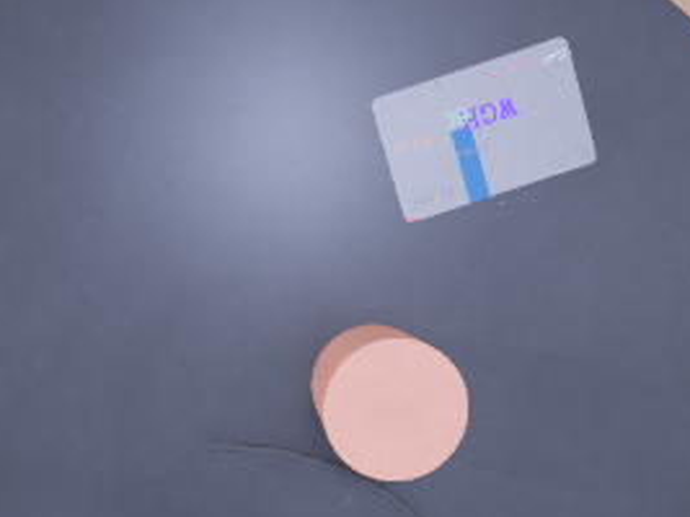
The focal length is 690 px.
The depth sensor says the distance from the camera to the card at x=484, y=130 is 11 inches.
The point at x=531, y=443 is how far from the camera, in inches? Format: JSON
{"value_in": 11.1}

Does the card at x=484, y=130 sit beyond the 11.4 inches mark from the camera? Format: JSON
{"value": false}

